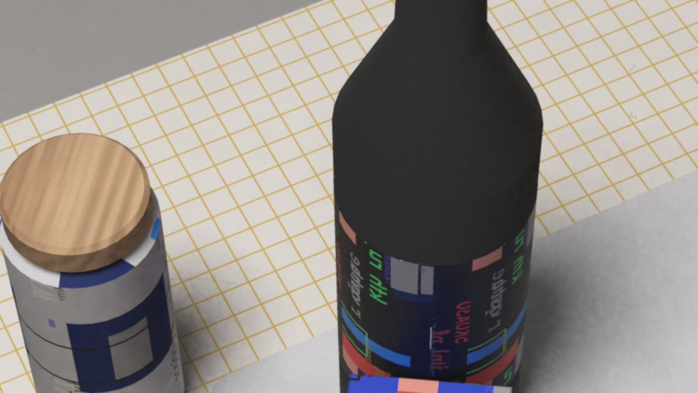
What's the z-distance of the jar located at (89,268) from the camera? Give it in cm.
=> 82.5
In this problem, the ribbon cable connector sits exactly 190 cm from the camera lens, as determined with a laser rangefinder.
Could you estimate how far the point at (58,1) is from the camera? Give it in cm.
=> 231.2
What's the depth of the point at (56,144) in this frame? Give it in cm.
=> 84.4
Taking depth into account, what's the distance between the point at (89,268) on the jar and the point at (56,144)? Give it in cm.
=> 5.2
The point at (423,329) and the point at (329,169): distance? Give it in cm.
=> 19.3
